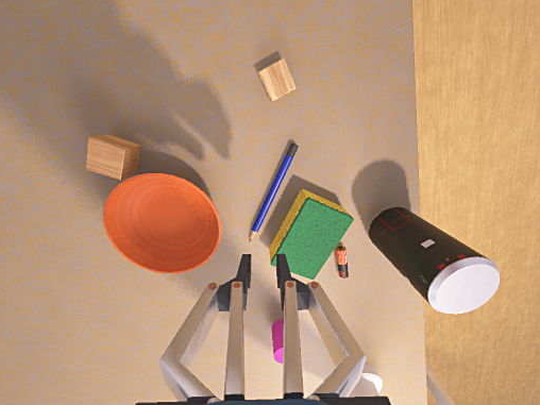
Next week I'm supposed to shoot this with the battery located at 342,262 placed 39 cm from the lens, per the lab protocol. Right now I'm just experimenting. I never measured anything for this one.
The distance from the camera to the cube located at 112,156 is 21.7 cm.
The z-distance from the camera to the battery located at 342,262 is 30.9 cm.
